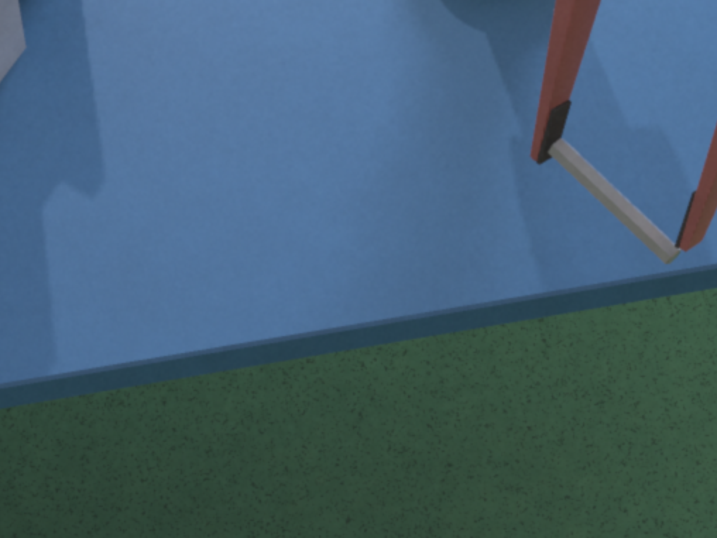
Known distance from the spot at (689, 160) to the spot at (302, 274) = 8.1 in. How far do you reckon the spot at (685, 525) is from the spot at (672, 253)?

Around 43.9 in.

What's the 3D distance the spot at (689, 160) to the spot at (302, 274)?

8.1 in.

